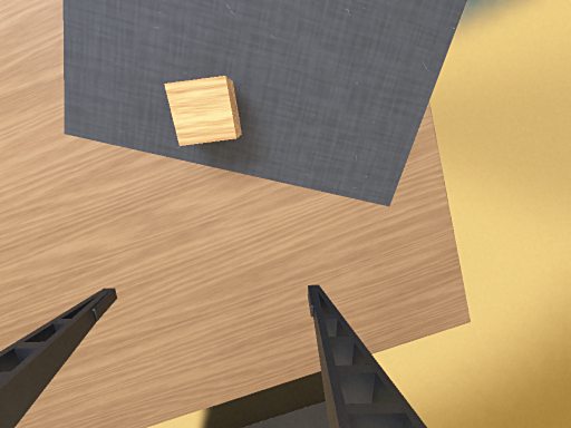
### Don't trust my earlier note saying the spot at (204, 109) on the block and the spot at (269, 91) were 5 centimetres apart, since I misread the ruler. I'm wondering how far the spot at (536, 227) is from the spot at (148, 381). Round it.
149 centimetres

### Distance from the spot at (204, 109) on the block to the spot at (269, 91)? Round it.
6 centimetres

